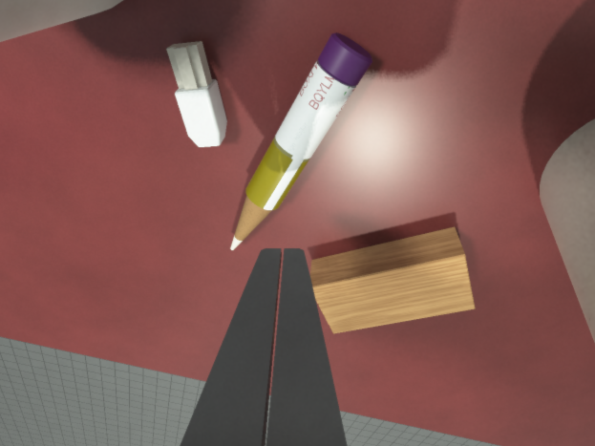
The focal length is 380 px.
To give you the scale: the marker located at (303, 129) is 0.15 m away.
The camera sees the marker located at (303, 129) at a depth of 0.15 m.
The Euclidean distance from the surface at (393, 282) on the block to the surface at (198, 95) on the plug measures 0.124 m.
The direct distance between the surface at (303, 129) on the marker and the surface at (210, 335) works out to 0.174 m.
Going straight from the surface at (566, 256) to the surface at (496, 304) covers 0.089 m.
